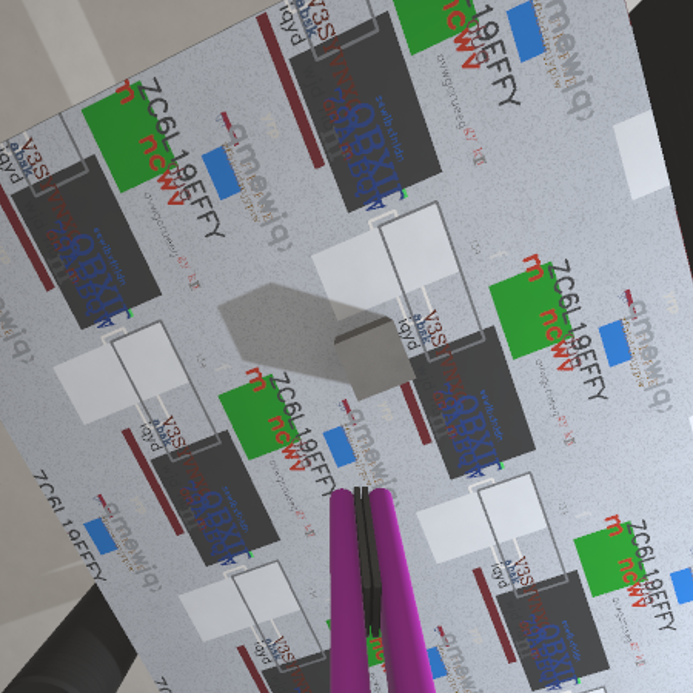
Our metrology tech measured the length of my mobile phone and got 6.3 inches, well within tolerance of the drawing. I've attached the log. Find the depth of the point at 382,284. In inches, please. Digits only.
11.1
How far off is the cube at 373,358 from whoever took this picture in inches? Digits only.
9.7
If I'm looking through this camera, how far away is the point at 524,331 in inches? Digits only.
11.3
